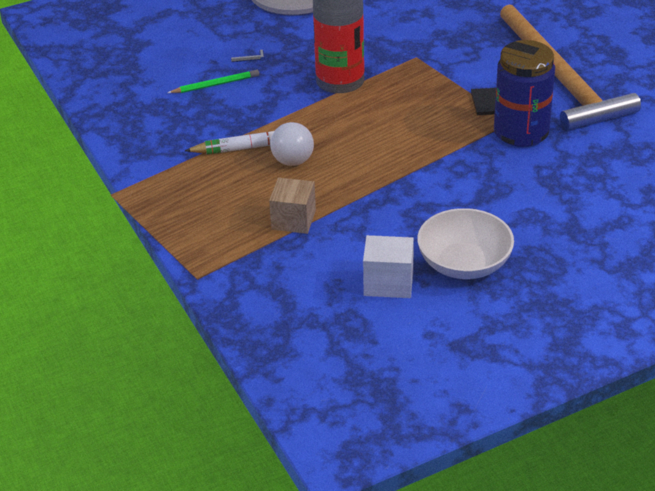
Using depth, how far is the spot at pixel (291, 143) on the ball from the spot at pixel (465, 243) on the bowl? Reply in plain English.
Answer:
Straight-line distance, the spot at pixel (291, 143) on the ball to the spot at pixel (465, 243) on the bowl: 0.27 metres.
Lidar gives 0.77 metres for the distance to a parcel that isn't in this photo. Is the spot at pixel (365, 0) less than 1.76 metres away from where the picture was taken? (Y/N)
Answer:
N
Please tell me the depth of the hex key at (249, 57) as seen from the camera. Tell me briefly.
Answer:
The hex key at (249, 57) sits 1.98 metres from the camera.
